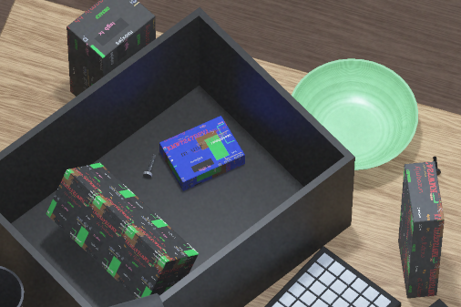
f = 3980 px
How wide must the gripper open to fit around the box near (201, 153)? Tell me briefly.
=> roughly 0.09 m
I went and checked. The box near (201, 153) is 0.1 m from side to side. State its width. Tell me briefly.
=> The stated value is 0.1 m.
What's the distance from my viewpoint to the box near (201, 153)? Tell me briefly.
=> Depth: 5.49 m.
